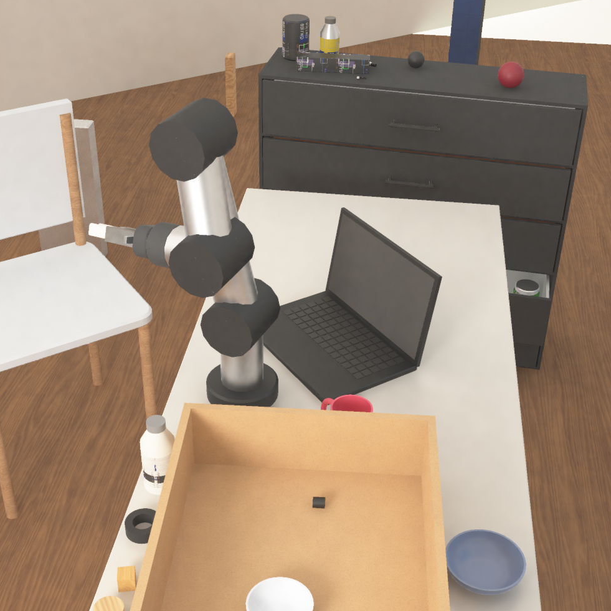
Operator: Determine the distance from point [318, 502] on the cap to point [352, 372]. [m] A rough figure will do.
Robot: About 0.3 m.
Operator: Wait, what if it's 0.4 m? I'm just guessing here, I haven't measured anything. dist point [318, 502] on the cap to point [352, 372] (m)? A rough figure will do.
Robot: About 0.3 m.
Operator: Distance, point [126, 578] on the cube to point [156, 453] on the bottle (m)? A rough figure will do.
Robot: About 0.2 m.
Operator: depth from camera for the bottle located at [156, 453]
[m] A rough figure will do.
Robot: About 1.5 m.
